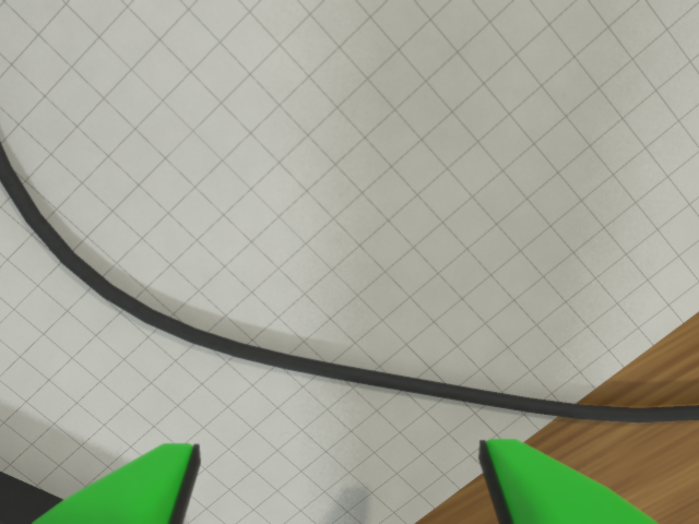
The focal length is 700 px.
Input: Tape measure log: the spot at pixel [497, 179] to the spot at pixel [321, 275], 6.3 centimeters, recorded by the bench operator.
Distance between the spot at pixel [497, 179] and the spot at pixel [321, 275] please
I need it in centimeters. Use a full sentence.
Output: A straight line from the spot at pixel [497, 179] to the spot at pixel [321, 275] would be 6.3 centimeters long.
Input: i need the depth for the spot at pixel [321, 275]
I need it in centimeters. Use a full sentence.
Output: Measured from the camera, the spot at pixel [321, 275] is 22.4 centimeters away.
